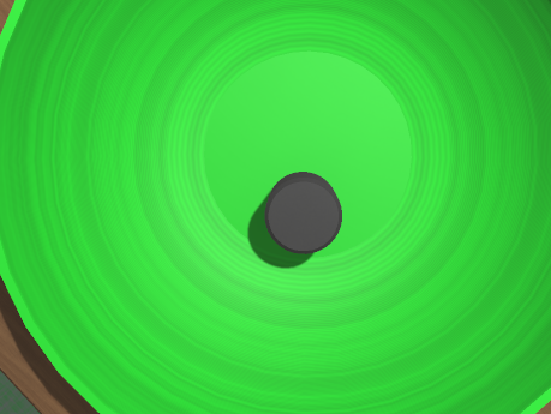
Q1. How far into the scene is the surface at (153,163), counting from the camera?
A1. Roughly 24.7 cm.

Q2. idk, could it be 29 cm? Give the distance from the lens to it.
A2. Roughly 24.7 cm.

